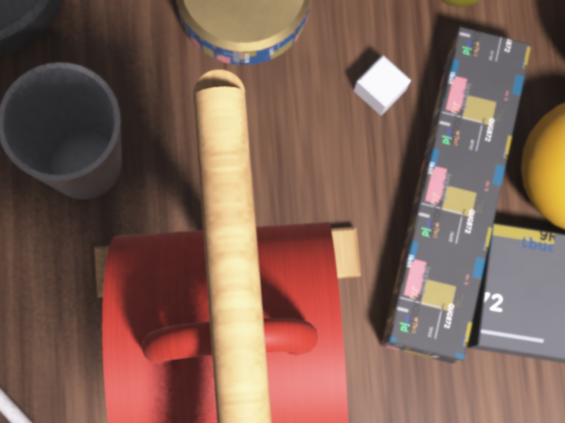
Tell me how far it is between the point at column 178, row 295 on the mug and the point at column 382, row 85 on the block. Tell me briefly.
Straight line: 346 mm.
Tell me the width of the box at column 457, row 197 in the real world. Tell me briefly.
It measures about 49 mm.
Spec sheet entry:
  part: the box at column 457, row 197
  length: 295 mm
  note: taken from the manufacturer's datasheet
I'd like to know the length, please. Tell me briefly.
It's 295 mm long.
